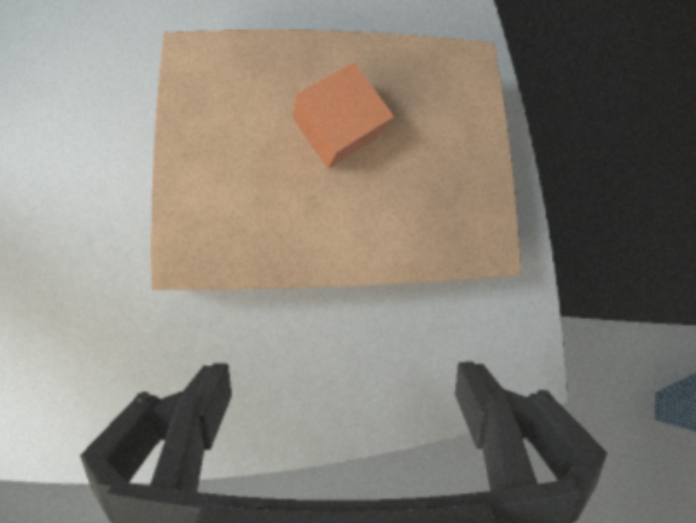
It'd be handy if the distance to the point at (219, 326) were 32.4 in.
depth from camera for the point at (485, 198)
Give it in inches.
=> Somewhere near 11.6 in.
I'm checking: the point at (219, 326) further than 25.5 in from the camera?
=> No
